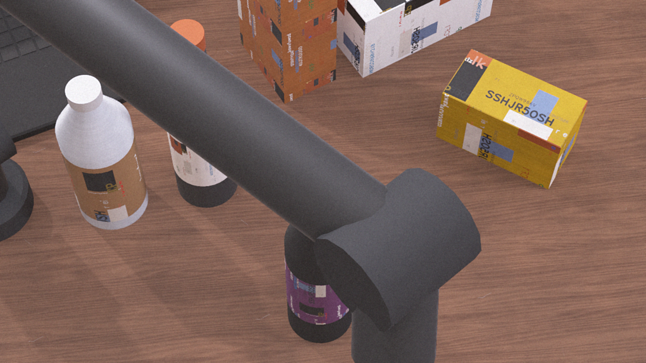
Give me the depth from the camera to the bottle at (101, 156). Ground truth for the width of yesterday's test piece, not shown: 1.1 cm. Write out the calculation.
Actual size ≈ 6.6 cm
Edges: (64, 163), (135, 140)
Size in the image = √((135 - 64)² + (163 - 140)²) = 75 px
Focal length ≈ 1210 px
Depth = focal length × actual size / size in the image = 1210 × 6.6 / 75 = 106.5 cm
